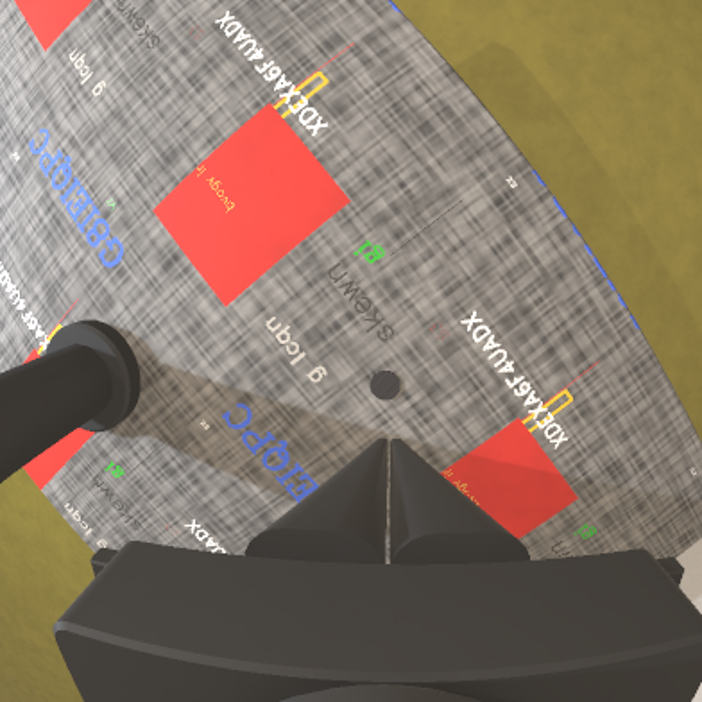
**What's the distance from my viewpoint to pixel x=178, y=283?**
34.6 centimetres

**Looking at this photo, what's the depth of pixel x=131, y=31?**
30.4 centimetres

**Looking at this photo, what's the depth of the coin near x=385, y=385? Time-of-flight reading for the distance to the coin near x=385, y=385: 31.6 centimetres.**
31.6 centimetres

